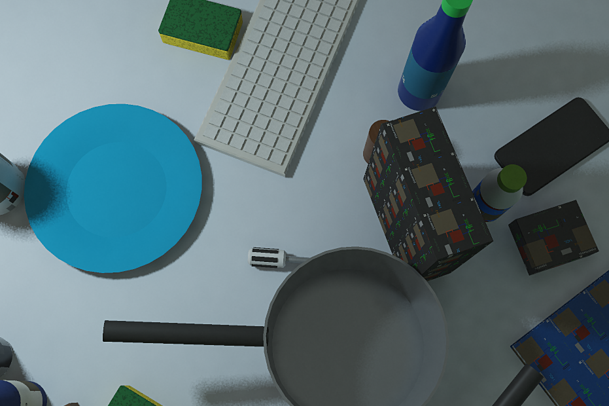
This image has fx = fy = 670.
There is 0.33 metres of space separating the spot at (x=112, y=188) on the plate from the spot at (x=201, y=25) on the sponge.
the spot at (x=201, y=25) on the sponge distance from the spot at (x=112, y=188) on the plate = 0.33 metres.
